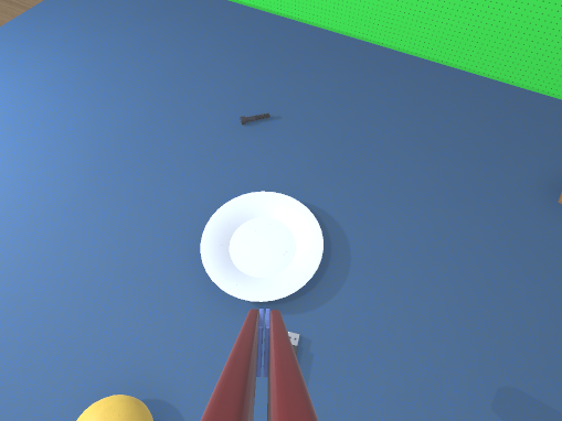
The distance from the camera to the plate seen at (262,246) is 42.7 cm.
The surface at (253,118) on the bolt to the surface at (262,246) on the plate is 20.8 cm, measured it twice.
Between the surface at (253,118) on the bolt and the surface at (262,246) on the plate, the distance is 20.8 cm.
